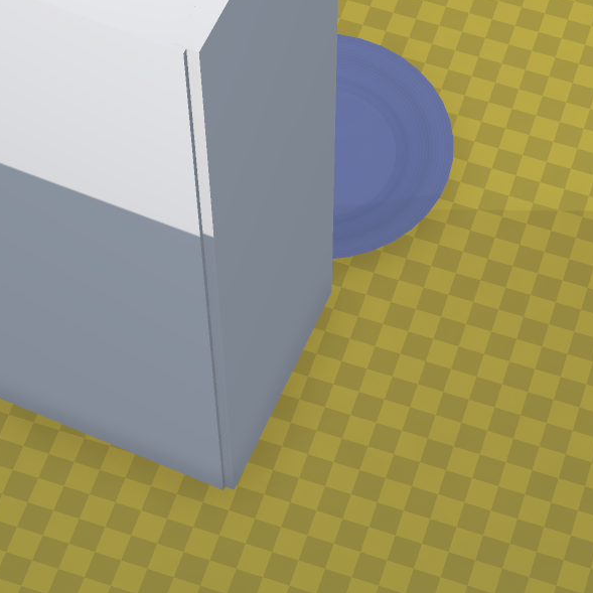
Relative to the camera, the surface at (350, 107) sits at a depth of 169.6 centimetres.
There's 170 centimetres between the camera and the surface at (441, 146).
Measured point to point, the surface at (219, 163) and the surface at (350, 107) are 56.4 centimetres apart.
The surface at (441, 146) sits 170 centimetres from the camera.
